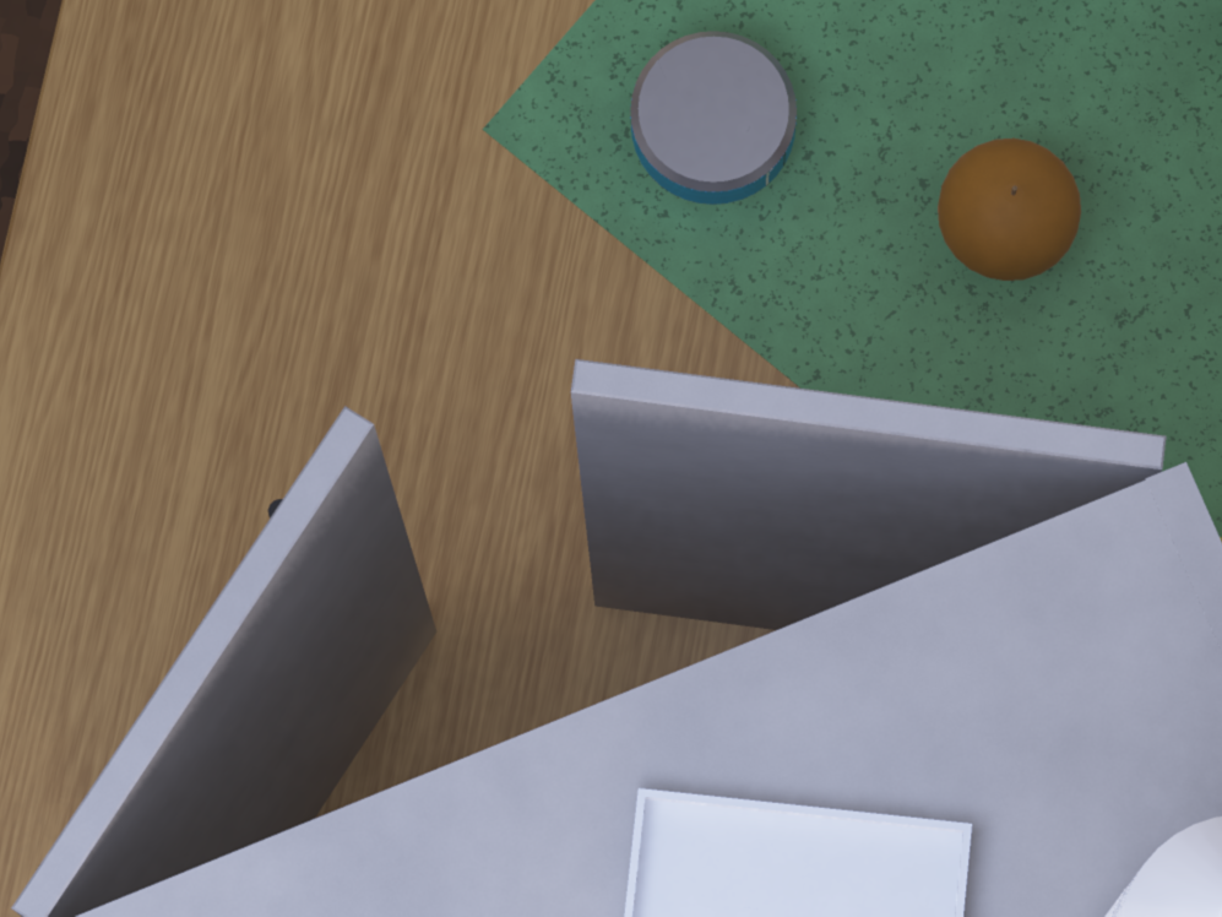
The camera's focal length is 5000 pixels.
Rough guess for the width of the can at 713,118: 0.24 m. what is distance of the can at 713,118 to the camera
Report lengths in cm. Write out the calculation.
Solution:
True size ≈ 8.4 cm
Edge pixels: (630, 117), (796, 117)
Size in the image = 796 − 630 = 166 px
Distance from the camera = focal length × true size ÷ size in the image = 5000 × 8.4 ÷ 166 = 253.0 cm
